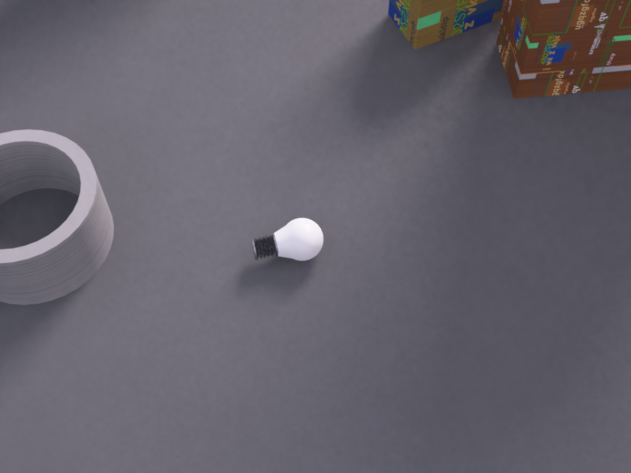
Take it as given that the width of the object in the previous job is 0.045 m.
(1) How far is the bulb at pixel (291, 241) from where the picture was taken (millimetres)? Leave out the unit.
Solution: 489
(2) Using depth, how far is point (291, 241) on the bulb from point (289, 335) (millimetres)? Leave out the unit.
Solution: 55
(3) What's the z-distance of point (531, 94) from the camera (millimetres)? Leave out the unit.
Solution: 573
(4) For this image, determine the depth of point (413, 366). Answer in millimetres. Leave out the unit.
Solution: 469
